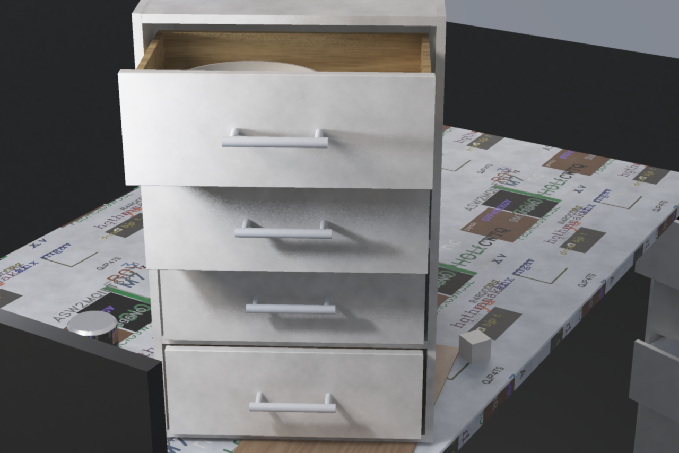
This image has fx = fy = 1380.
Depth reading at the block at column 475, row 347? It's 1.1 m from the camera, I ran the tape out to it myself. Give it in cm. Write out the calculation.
Depth ≈ 110.0 cm, as given
So the depth is 110.0 cm.
